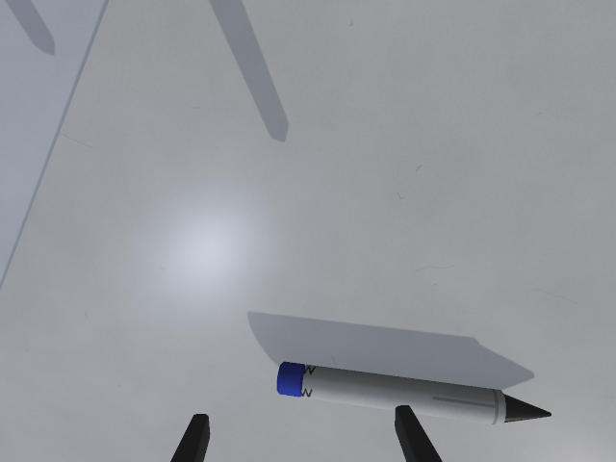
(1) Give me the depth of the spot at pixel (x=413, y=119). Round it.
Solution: 13 centimeters
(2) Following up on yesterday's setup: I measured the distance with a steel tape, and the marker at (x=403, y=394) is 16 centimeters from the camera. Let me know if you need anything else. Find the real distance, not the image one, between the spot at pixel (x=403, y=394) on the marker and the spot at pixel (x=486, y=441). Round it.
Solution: 5 centimeters
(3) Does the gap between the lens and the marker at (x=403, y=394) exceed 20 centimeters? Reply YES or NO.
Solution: NO
